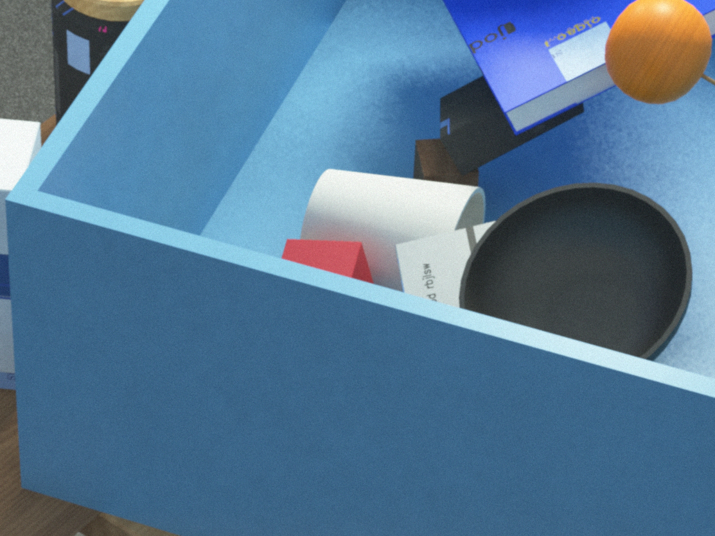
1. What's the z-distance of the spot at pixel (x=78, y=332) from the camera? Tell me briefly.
The camera is separated from the spot at pixel (x=78, y=332) by 173 cm.
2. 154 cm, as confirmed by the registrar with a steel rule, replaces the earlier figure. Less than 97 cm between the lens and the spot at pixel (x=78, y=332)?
no
